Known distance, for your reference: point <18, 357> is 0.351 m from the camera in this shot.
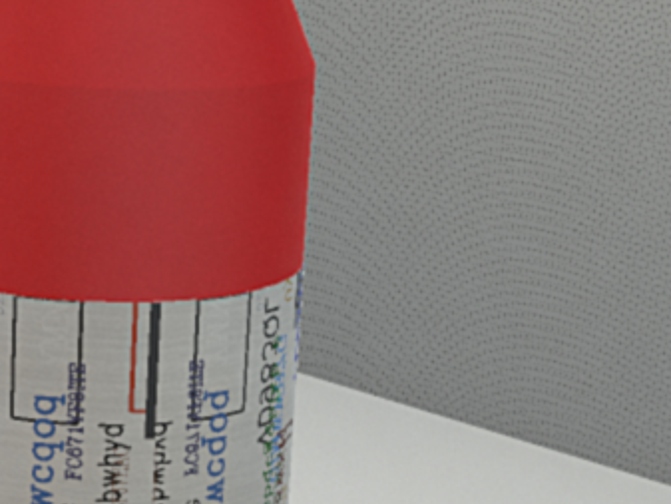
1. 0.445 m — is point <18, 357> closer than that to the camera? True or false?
true
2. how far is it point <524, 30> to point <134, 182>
approx. 2.76 m
